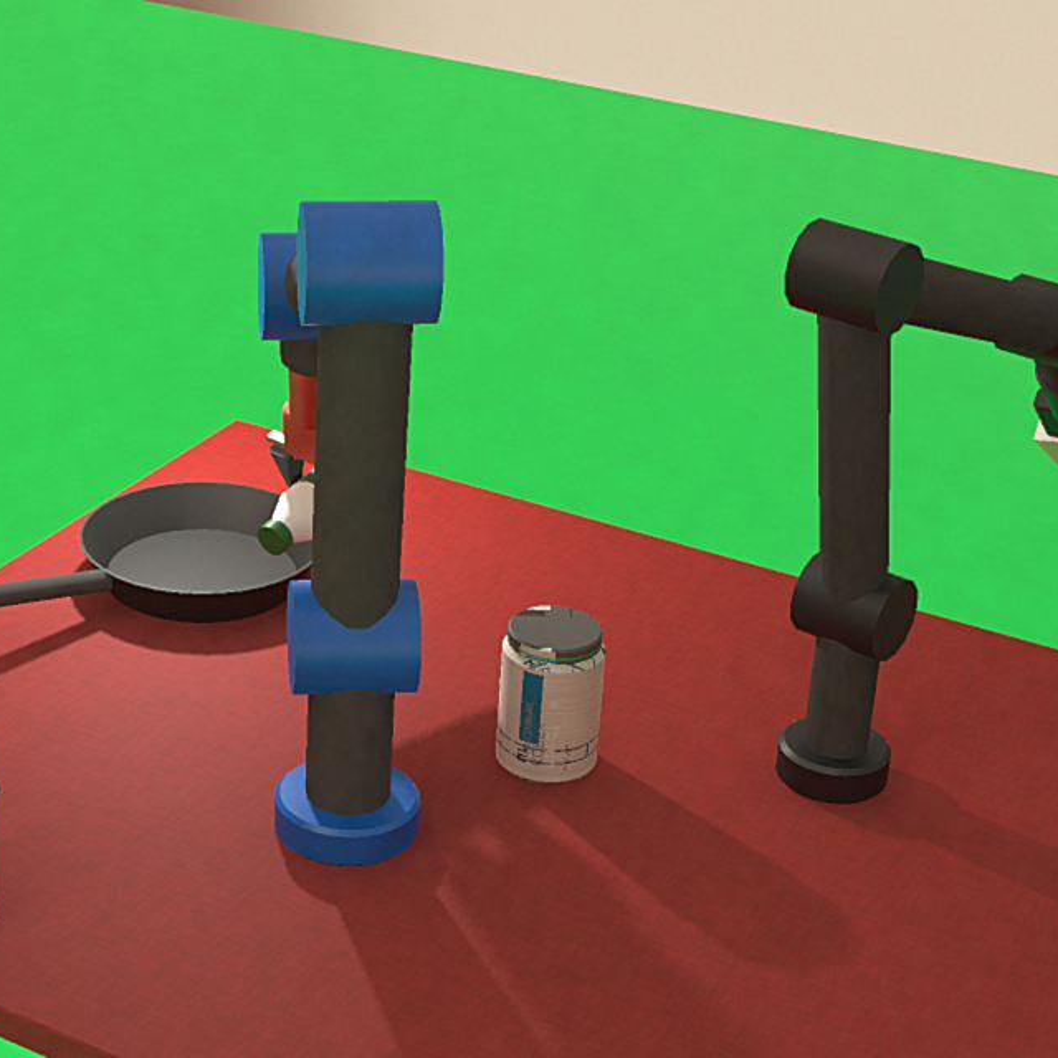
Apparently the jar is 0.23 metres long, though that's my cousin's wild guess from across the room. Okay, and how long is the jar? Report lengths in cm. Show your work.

Distance from the camera ≈ 216.5 cm
Opposite edges: (544, 783), (556, 605)
Apparent size = √((556 − 544)² + (783 − 605)²) = 178 px
Focal length ≈ 2550 px
Physical size = distance from the camera × apparent size ÷ focal length = 216.5 × 178 ÷ 2550 = 15.1 cm
